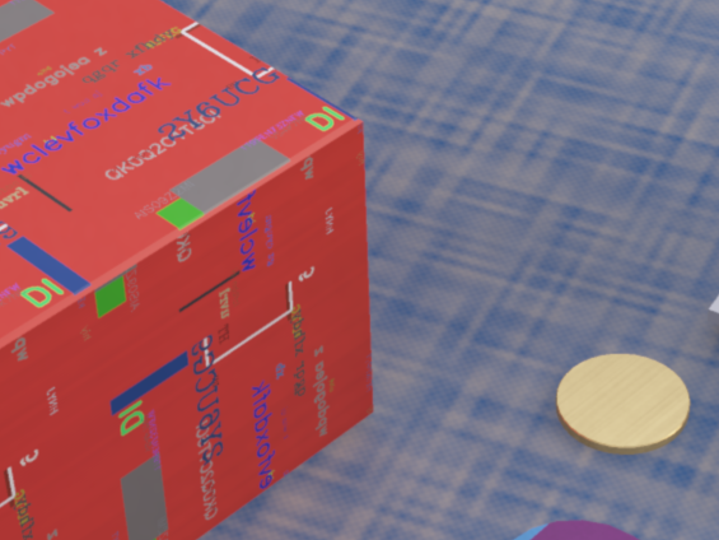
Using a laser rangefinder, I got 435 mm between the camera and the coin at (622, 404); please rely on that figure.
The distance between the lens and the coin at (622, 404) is 435 mm.
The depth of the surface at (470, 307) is 459 mm.
